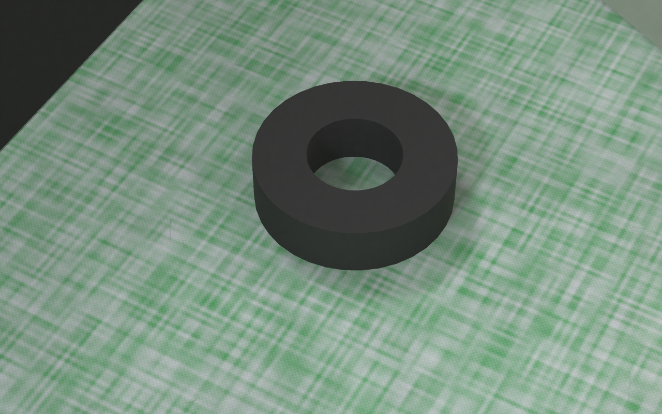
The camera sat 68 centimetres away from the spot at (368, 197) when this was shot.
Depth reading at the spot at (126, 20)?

About 79.1 centimetres.

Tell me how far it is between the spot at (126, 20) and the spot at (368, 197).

About 18.6 centimetres.

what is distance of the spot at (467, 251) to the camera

About 69.3 centimetres.

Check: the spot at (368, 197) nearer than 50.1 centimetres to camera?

No.

